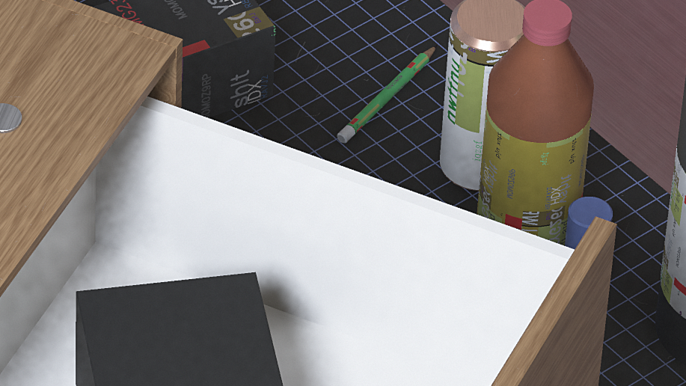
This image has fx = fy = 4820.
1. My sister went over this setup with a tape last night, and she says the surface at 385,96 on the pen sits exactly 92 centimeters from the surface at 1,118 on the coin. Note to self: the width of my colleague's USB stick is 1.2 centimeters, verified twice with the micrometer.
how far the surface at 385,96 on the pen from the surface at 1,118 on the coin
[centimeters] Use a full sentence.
Measured point to point, the surface at 385,96 on the pen and the surface at 1,118 on the coin are 92 centimeters apart.
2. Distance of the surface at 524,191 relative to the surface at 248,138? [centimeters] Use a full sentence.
Going straight from the surface at 248,138 to the surface at 524,191 covers 66 centimeters.
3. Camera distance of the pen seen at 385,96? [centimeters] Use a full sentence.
The range from the camera to the pen seen at 385,96 is 400 centimeters.
